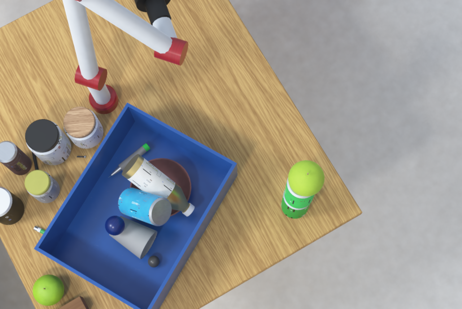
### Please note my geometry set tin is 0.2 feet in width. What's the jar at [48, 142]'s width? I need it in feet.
0.3 feet

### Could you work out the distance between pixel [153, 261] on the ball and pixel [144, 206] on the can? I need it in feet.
0.5 feet

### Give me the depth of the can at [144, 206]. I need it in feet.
5.6 feet

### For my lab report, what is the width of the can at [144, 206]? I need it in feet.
0.2 feet

